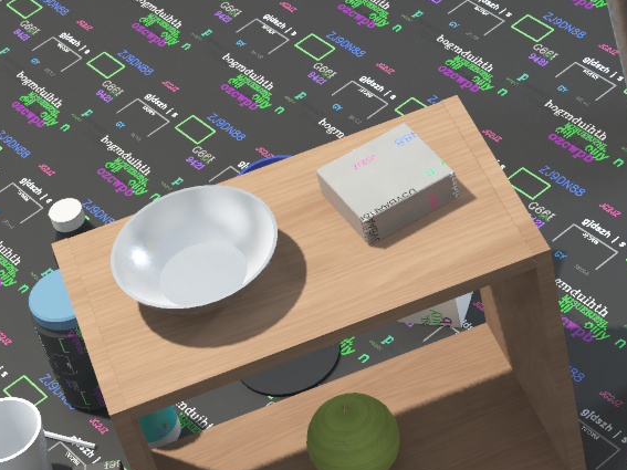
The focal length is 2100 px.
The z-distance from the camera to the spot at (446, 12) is 2.24 metres.
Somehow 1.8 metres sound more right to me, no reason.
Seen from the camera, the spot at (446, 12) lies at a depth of 2.24 metres.
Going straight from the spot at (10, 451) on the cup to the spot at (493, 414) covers 0.43 metres.
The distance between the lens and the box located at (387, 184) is 1.61 metres.
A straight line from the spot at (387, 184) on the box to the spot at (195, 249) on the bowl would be 0.16 metres long.
